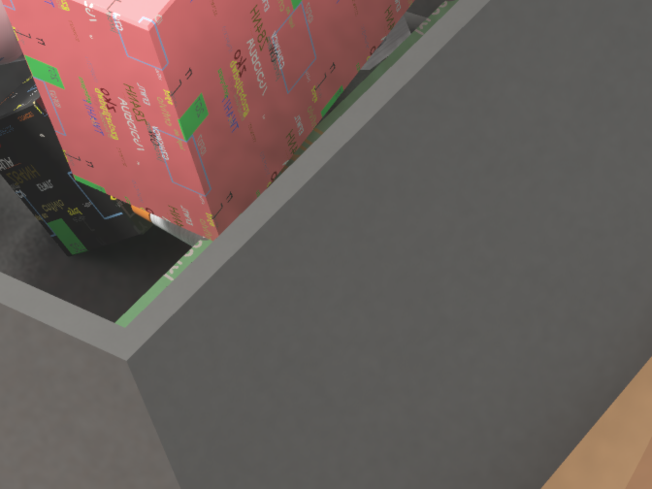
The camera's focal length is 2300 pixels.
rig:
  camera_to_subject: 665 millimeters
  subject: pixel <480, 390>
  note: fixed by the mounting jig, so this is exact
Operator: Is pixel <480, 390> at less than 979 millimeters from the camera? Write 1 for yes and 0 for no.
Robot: 1
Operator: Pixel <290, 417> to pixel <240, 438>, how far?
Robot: 19 millimeters.
